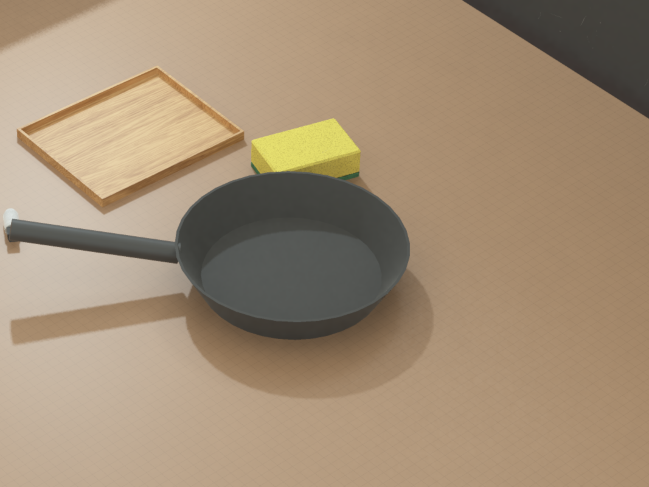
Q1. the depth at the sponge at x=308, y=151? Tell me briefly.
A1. Approximately 2.7 metres.

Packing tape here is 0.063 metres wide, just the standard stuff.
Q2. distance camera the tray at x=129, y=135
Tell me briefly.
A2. 2.77 metres from the camera.

